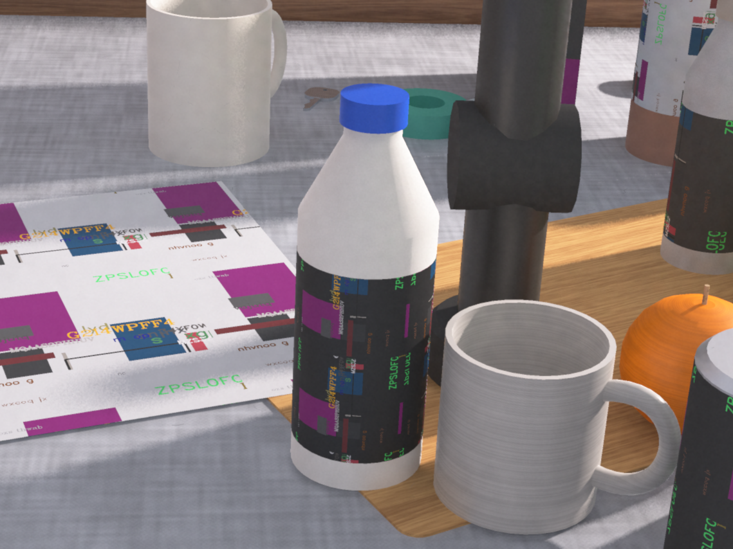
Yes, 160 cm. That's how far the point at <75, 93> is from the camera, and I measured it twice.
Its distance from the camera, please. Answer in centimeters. 160 cm
